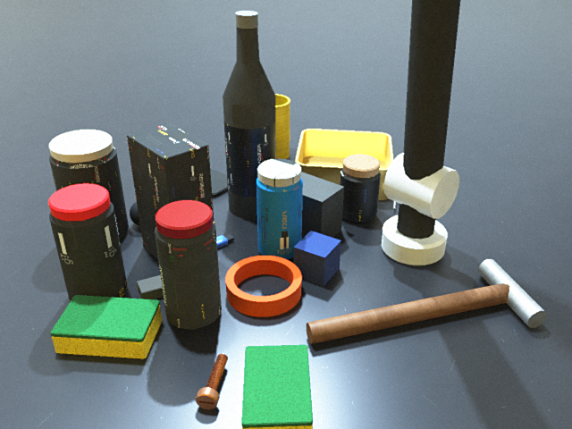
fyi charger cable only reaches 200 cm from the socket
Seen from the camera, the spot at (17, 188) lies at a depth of 98.7 cm.
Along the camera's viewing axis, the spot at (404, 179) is 75.9 cm out.
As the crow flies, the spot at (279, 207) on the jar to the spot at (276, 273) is 9.1 cm.
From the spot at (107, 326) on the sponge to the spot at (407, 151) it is 41.7 cm.
